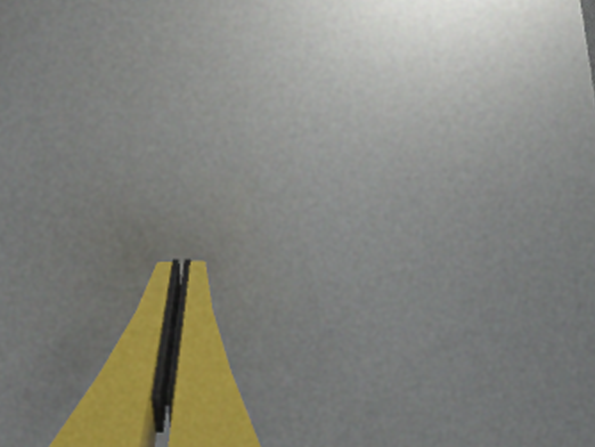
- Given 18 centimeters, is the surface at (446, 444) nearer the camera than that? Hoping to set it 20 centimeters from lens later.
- Yes.
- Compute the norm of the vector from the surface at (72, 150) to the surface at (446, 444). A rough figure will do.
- 12 centimeters.
